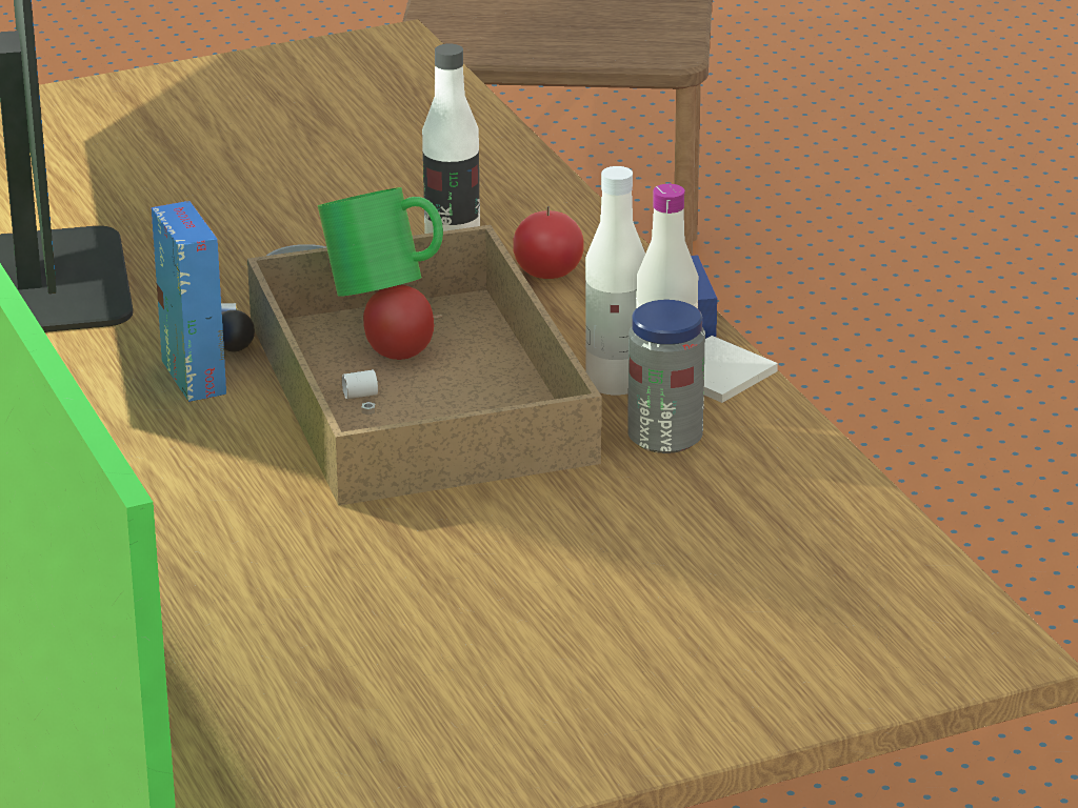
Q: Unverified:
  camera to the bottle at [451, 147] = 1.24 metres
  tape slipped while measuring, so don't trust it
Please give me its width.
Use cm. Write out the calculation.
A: Distance ~ 349.6 cm
Endpoints: (422, 138), (478, 137)
Size in pixels = sqrt((478 - 422)**2 + (138 - 137)**2) = 56 px
Focal length ~ 3300 px
Real size = distance * size in pixels / focal length = 349.6 * 56 / 3300 = 5.9 cm
